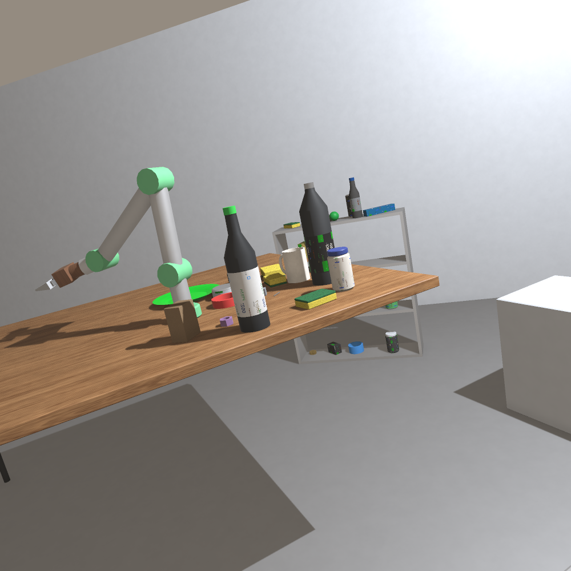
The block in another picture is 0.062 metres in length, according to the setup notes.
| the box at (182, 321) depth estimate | 1.142 metres |
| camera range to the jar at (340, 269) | 1.307 metres |
